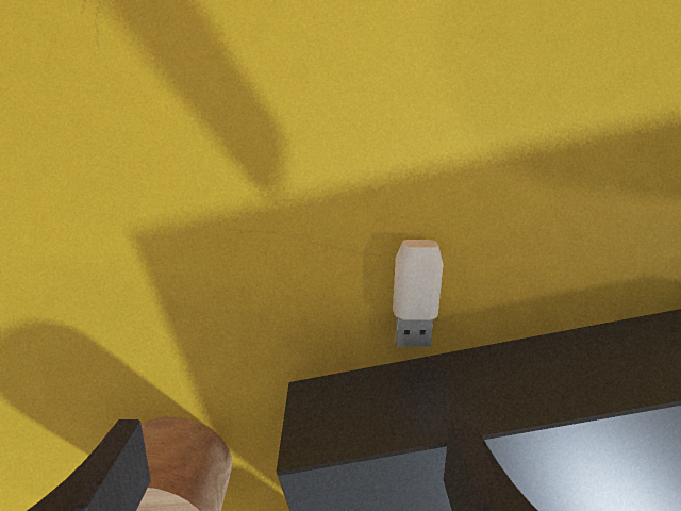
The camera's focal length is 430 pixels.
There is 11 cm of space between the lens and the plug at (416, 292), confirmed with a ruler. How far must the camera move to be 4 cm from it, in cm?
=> That would be 7 cm.
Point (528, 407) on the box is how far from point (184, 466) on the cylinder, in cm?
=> It comes to 9.1 cm.
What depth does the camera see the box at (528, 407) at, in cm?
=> The camera is 10.1 cm from the box at (528, 407).
